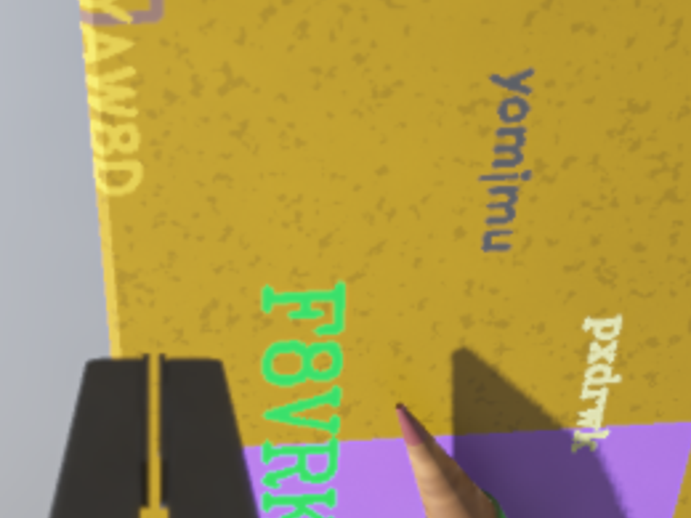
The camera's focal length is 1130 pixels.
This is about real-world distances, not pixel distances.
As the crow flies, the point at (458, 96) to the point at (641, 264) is 5 centimeters.
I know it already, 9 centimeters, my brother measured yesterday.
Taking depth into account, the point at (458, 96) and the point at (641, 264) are 9 centimeters apart.
